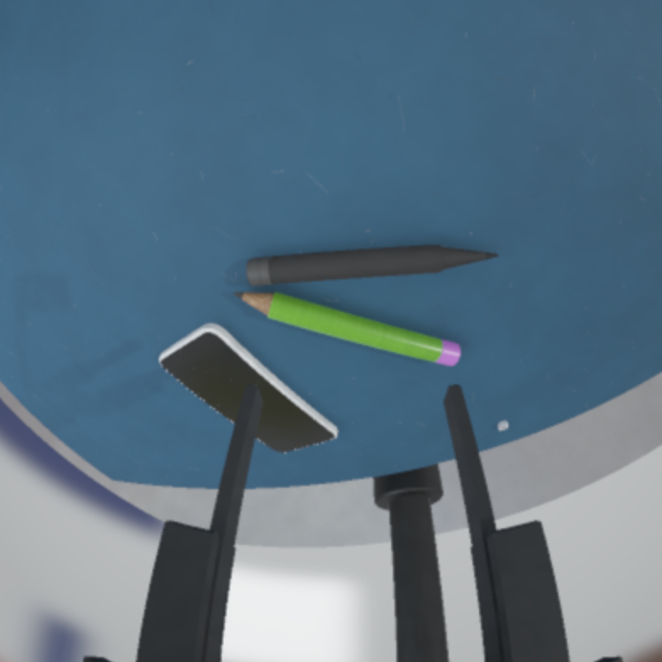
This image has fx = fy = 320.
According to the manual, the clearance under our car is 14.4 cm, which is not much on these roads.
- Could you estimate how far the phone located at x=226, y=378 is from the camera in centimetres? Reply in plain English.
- The distance from the camera to the phone located at x=226, y=378 is 23.9 cm.
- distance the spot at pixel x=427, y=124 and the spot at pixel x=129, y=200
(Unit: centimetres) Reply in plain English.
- A string stretched from the spot at pixel x=427, y=124 to the spot at pixel x=129, y=200 would measure 17.2 cm.
